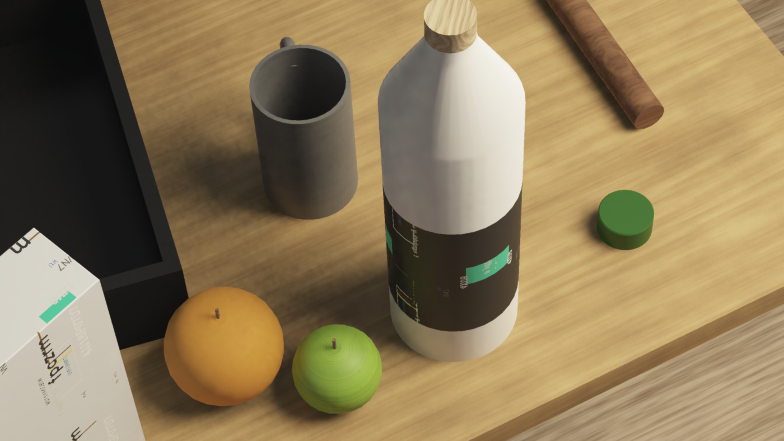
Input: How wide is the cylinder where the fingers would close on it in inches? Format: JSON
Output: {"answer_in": 1.5}
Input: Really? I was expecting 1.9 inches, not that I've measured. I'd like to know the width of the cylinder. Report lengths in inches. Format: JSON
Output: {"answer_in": 1.5}
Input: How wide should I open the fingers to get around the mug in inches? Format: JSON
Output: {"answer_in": 2.6}
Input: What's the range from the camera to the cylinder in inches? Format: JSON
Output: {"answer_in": 54.3}
